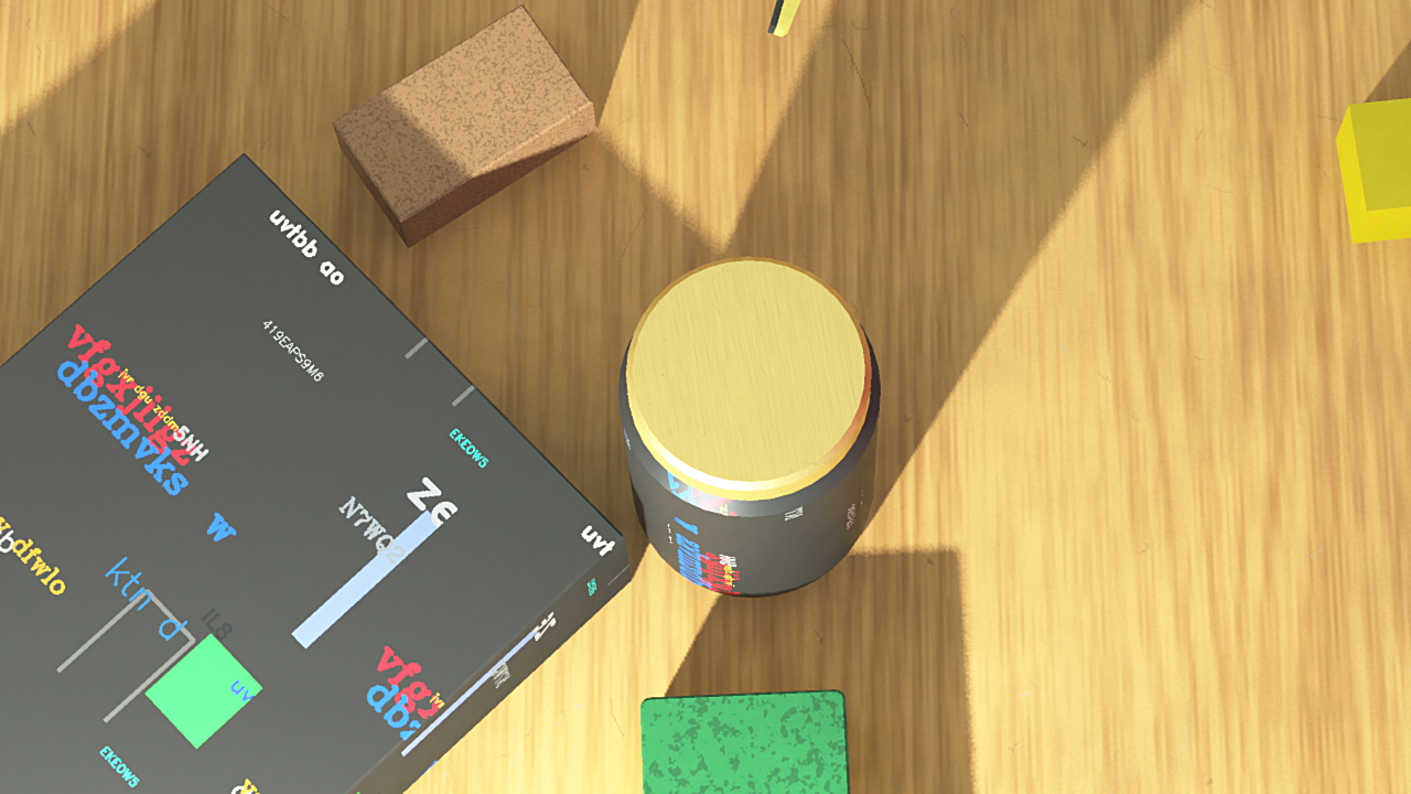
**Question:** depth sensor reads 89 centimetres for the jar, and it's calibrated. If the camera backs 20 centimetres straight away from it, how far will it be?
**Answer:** That comes to 109 centimetres.

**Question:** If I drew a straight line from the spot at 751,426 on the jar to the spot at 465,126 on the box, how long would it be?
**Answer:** I get 15.4 centimetres.

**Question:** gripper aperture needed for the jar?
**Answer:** 6.2 centimetres

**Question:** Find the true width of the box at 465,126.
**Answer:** 3.9 centimetres

